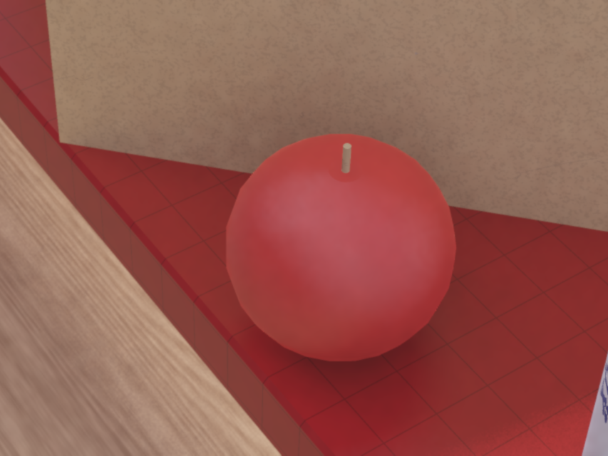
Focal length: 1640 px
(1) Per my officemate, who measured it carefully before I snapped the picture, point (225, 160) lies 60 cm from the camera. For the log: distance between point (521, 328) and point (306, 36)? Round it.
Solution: 12 cm
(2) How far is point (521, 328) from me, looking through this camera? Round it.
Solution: 55 cm
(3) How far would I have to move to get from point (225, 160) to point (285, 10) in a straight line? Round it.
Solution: 8 cm
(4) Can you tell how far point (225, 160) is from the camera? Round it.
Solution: 60 cm
